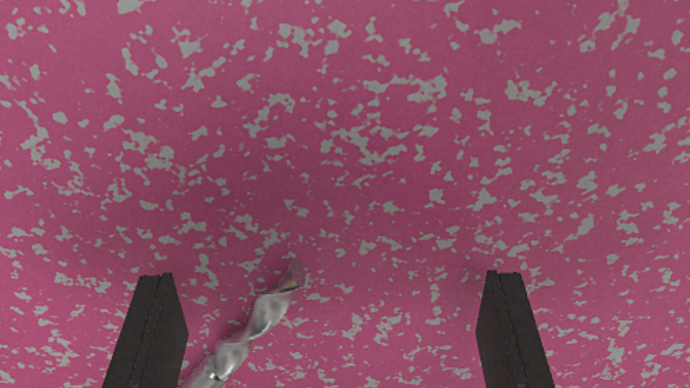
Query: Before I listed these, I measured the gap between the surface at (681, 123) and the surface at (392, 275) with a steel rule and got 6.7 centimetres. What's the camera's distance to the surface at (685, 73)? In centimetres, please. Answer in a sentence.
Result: That's 11.2 centimetres.
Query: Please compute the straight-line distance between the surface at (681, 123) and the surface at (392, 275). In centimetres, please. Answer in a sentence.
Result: It's 6.7 centimetres, as stated.
